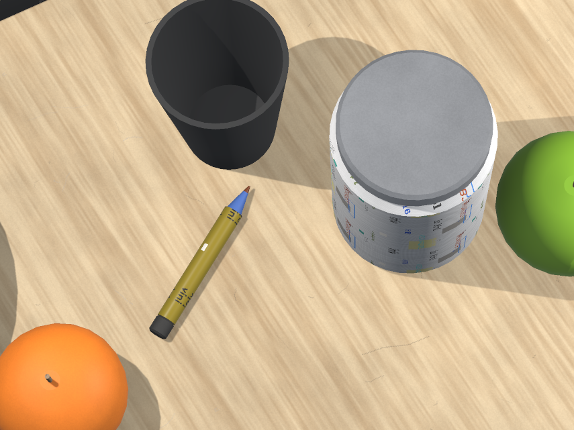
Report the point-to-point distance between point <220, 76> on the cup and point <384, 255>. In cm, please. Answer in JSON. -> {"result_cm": 14.1}
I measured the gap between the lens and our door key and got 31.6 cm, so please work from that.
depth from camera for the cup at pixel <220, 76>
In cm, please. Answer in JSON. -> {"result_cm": 120}
